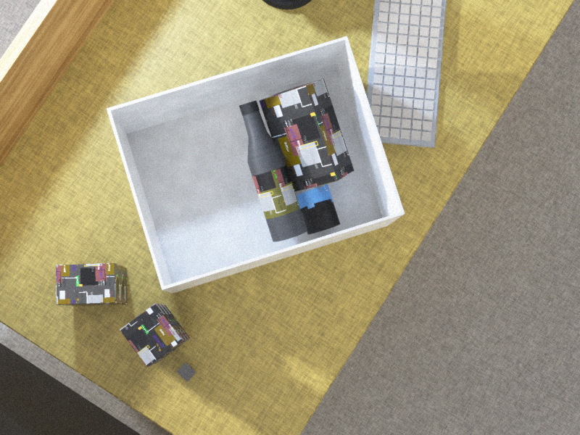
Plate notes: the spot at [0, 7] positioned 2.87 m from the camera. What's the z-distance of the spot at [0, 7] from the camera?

2.87 m

